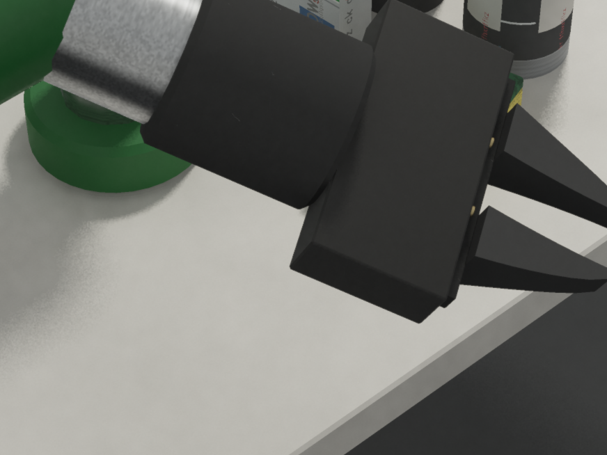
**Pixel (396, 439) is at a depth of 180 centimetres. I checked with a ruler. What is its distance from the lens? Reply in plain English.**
The camera depth at pixel (396, 439) is 180 centimetres.

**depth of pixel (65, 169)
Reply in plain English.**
Relative to the camera, pixel (65, 169) sits at a depth of 111.5 centimetres.

